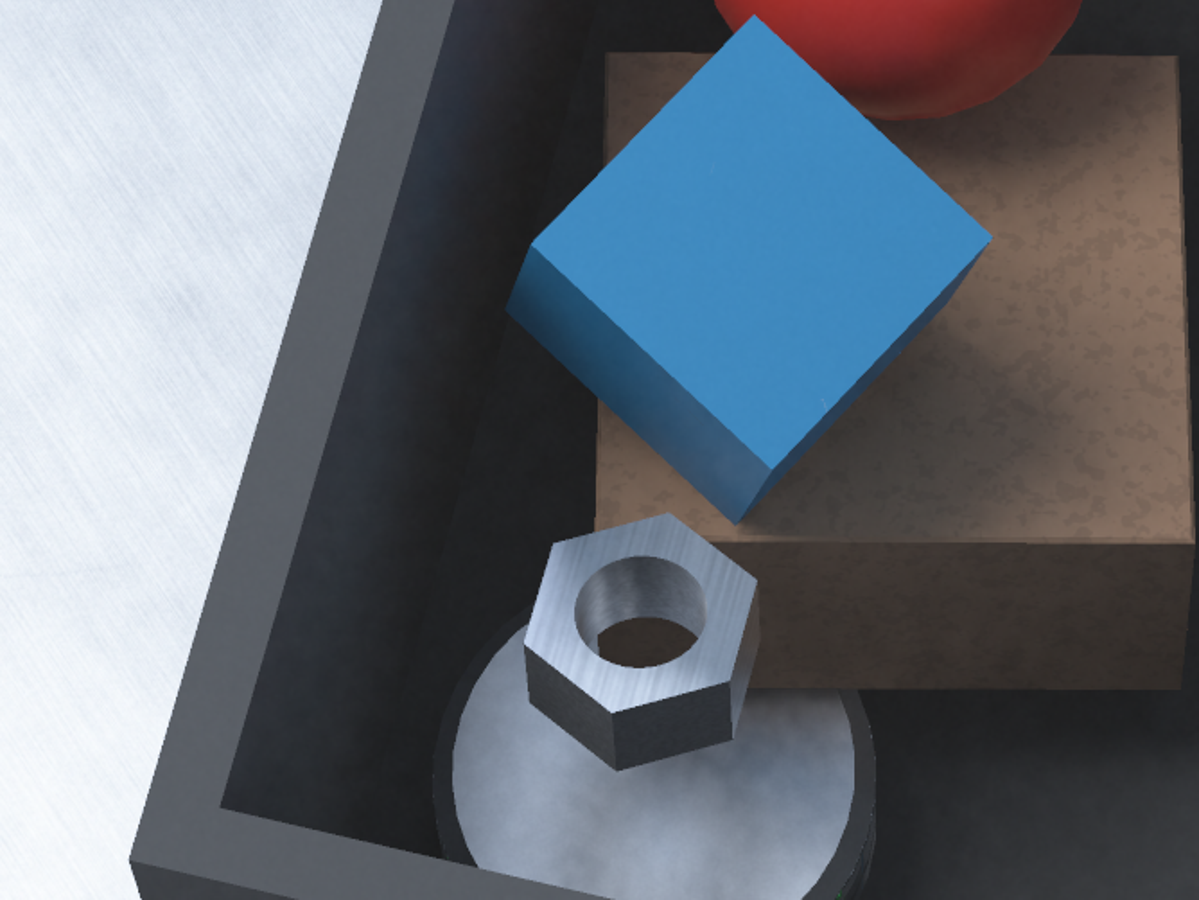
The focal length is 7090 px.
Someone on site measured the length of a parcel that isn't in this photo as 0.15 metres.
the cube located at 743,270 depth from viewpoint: 1.26 metres
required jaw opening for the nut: 0.04 metres
